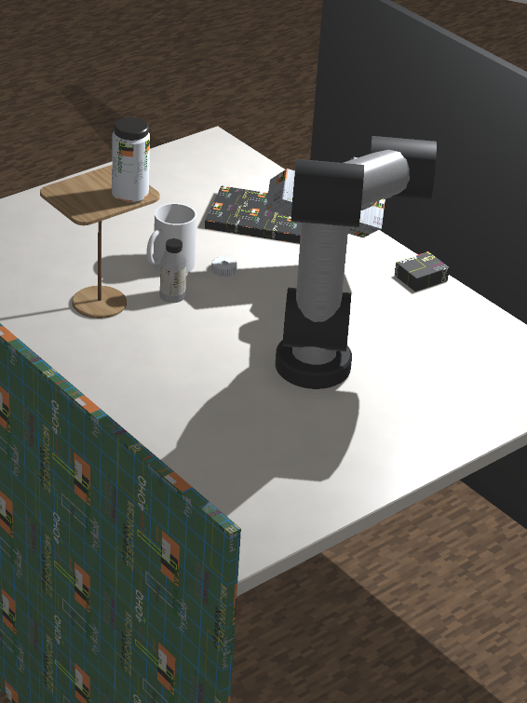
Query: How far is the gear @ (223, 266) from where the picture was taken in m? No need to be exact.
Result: ~3.4 metres
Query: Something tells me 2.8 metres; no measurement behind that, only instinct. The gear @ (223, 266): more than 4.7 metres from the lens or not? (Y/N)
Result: N
